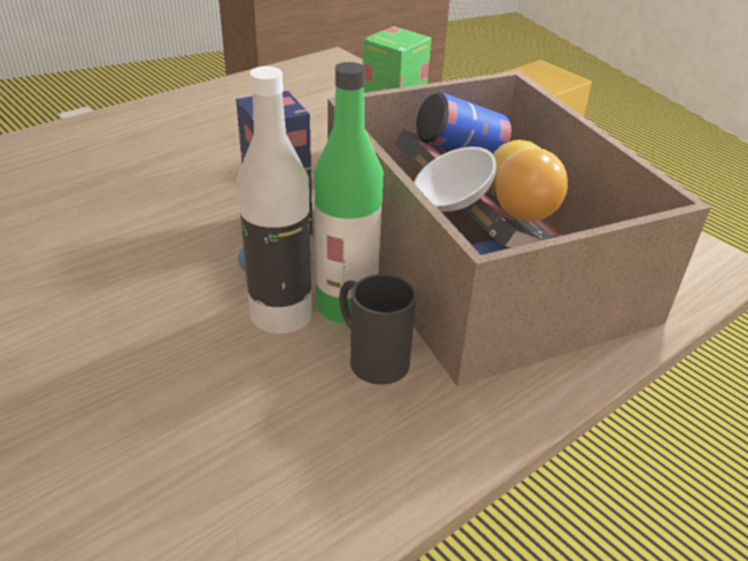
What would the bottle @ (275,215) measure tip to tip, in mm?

About 304 mm

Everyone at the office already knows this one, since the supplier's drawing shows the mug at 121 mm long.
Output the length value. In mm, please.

121 mm

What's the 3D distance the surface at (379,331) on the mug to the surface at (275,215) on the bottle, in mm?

About 164 mm

